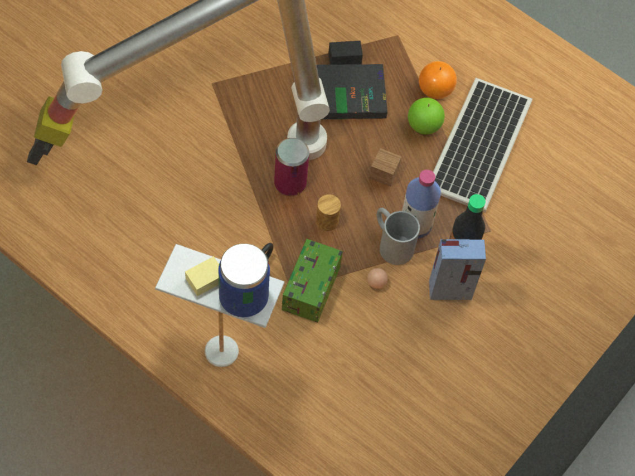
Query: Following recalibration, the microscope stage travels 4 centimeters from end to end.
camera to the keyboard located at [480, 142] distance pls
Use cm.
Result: 277
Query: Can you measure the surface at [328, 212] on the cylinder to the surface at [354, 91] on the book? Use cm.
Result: 33
